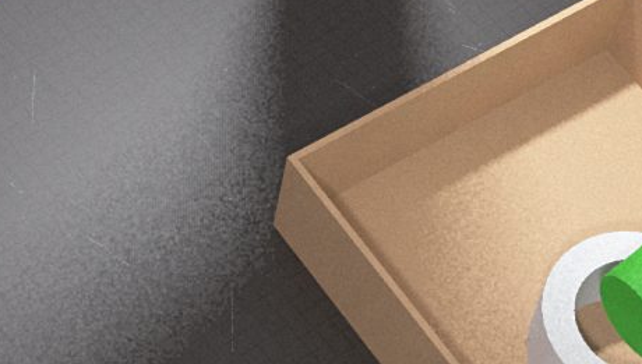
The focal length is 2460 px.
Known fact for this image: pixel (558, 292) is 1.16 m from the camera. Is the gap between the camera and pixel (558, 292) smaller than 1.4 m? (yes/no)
yes

